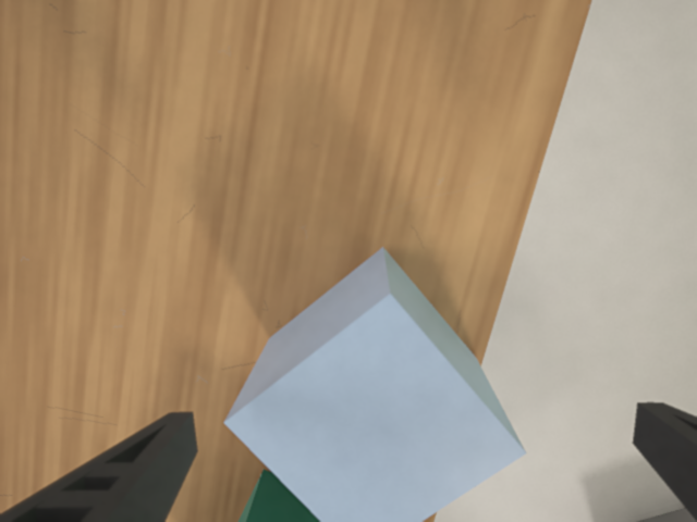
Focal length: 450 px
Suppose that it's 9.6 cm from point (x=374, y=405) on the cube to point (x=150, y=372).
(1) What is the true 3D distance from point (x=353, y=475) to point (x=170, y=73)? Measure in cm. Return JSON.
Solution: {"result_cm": 12.6}
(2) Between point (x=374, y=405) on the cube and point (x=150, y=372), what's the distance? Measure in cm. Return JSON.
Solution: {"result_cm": 9.6}
